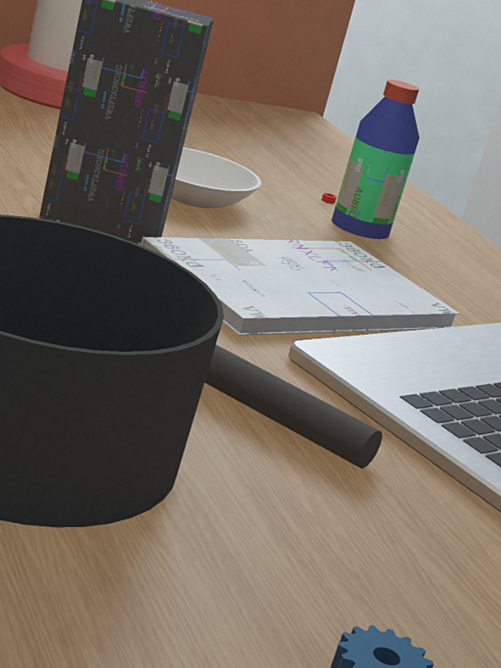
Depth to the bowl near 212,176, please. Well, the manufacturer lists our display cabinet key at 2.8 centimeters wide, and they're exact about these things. I'd estimate 120.1 centimeters.
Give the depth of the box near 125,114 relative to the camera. 97.2 centimeters from the camera.
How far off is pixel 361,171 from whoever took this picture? 117 centimeters or so.
